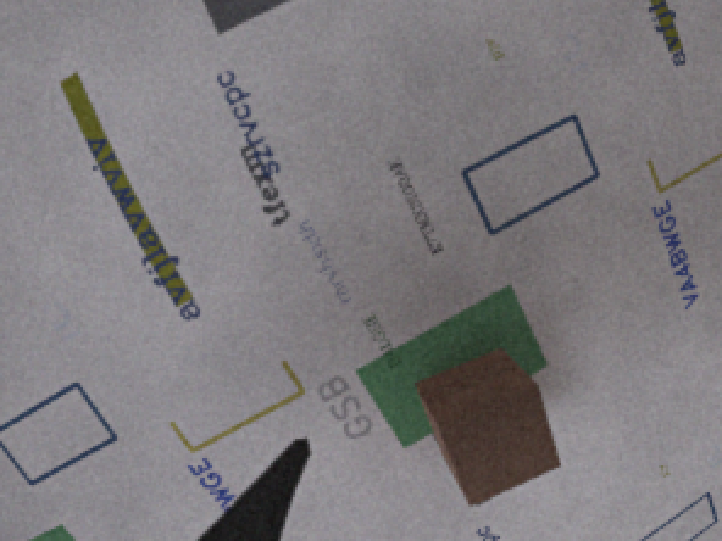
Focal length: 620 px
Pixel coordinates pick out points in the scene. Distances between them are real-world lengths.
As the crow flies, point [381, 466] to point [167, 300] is 85 mm.
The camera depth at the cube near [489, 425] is 164 mm.
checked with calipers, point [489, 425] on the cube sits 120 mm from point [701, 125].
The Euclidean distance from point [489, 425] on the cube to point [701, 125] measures 120 mm.
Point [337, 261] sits 175 mm from the camera.
